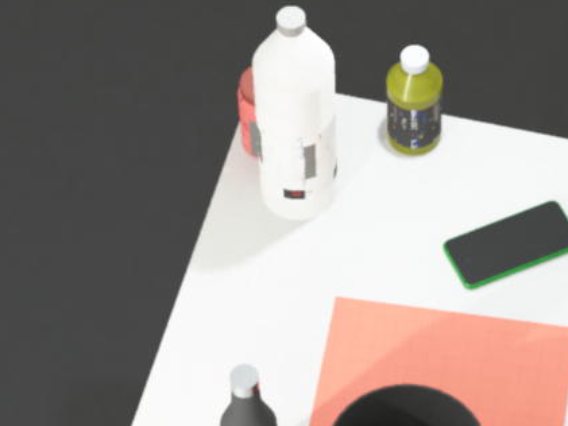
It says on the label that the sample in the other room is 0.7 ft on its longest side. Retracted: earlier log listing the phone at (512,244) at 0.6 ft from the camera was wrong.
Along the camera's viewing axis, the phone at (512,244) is 10.5 ft out.
